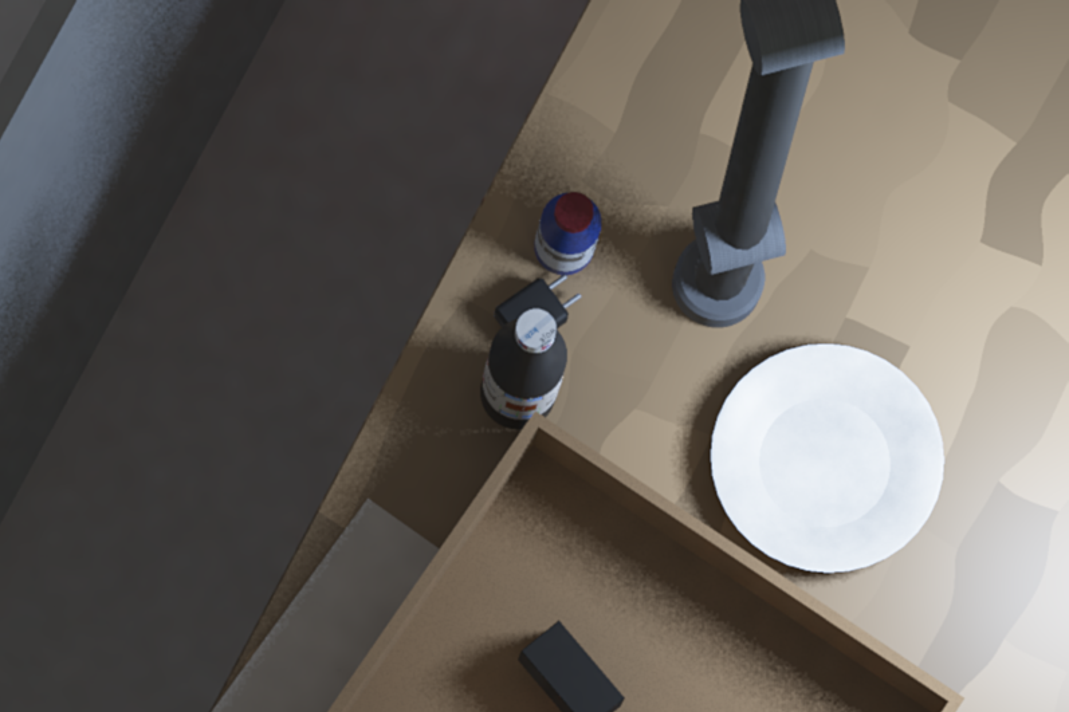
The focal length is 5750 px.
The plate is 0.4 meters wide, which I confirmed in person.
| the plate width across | 0.4 meters |
